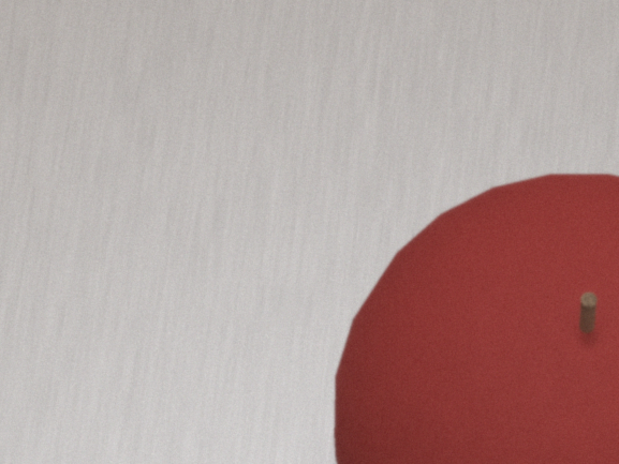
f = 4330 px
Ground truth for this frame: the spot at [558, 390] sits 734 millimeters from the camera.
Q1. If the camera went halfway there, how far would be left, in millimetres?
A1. 367 millimeters.

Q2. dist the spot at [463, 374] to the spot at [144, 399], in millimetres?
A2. Roughly 102 millimeters.

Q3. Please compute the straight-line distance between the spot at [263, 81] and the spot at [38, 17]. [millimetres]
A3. Roughly 47 millimeters.

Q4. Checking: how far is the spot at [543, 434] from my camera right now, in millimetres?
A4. Roughly 733 millimeters.

